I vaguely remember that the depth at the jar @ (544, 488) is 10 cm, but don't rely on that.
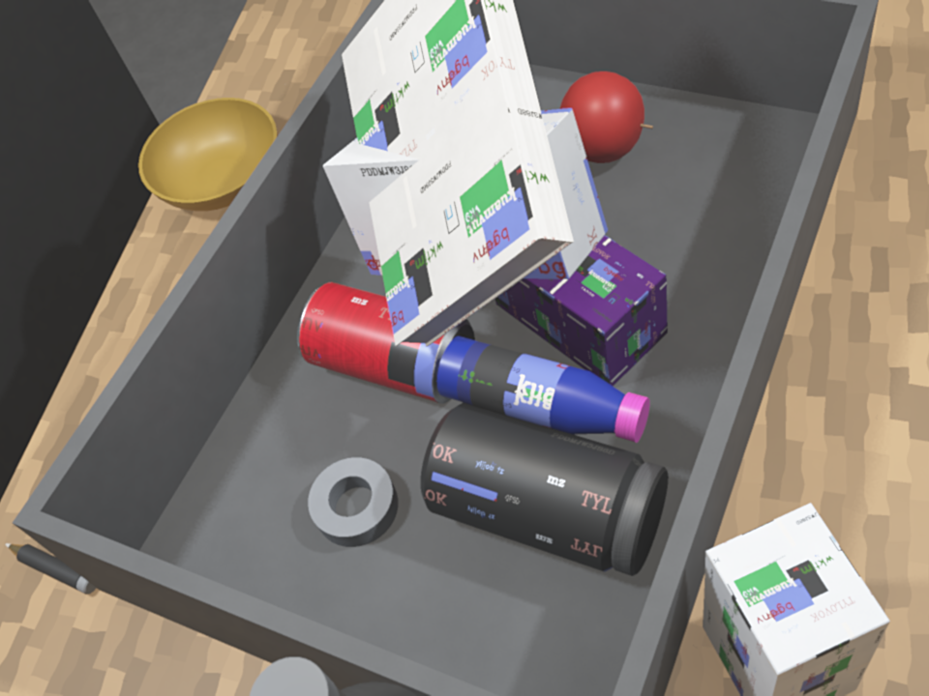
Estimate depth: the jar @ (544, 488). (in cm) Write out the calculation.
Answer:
Real span: about 7.6 cm
Opposite edges: (525, 544), (559, 432)
Span in pixels = sqrt((559 - 525)^2 + (544 - 432)^2) = 117 px
Focal length: about 1040 px
Distance = focal length * real span / span in pixels = 1040 * 7.6 / 117 = 67.6 cm
